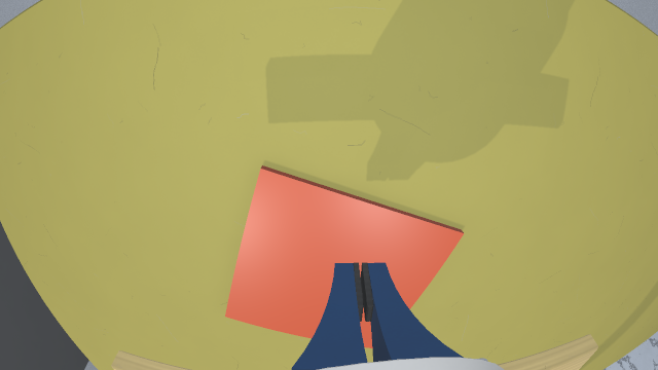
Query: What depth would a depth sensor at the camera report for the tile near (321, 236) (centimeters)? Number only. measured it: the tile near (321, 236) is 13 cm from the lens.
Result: 13
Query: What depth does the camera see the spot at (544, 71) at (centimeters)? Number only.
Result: 10.1
